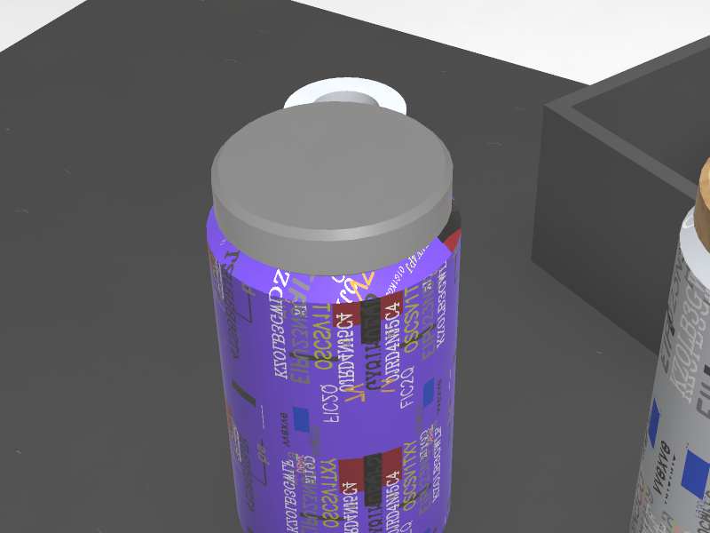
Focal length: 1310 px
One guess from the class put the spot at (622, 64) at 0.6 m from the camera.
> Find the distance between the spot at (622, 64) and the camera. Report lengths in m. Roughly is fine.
0.66
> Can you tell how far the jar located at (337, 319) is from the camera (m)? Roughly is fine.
0.34
